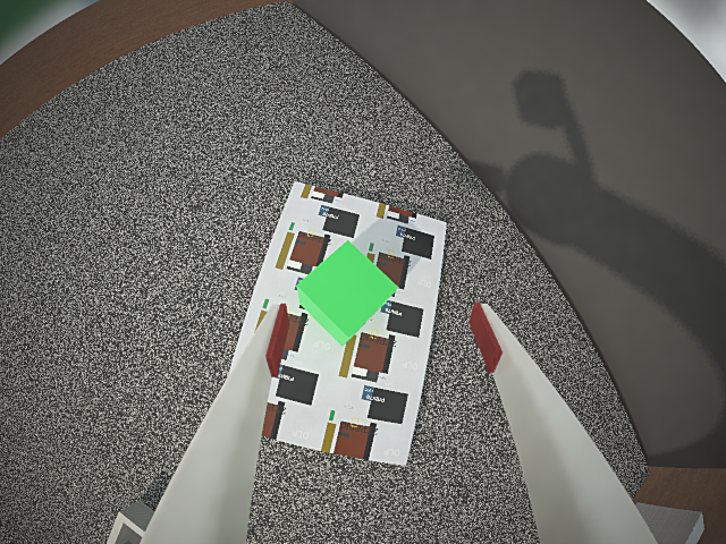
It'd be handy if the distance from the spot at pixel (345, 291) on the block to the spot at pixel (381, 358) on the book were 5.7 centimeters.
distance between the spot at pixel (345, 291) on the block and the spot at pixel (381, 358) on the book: 7.4 centimeters
